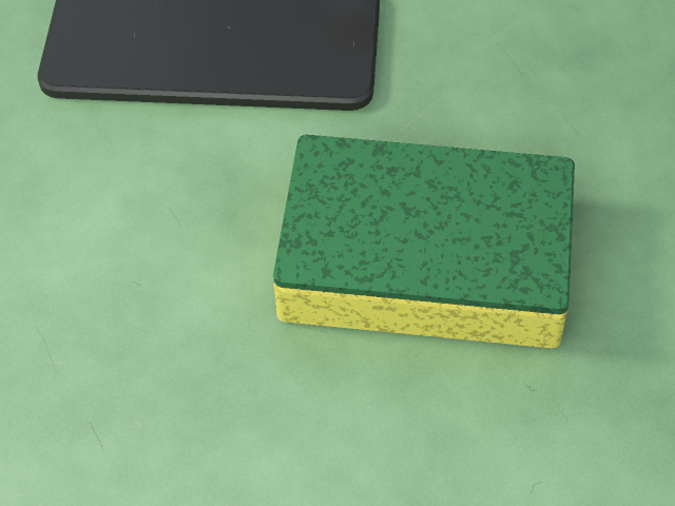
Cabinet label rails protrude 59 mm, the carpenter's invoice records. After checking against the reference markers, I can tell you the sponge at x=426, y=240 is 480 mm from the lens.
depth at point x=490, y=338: 485 mm
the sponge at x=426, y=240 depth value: 480 mm
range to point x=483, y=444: 467 mm
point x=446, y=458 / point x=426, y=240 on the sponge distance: 73 mm
